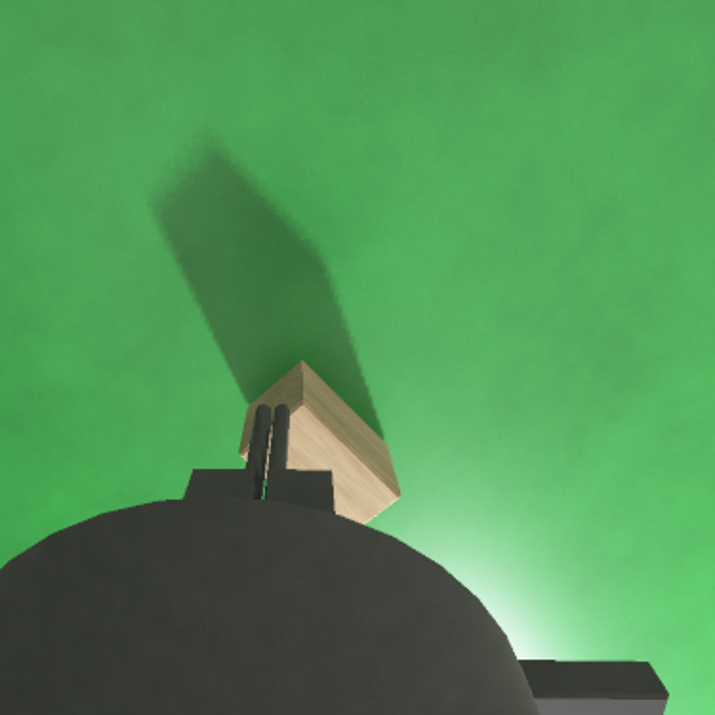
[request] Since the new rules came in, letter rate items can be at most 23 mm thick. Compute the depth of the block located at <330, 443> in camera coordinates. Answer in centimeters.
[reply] 21.1 cm
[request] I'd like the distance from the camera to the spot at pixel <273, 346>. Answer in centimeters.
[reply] 23.8 cm
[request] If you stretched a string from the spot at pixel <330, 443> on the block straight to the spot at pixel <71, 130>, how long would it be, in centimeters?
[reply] 15.9 cm
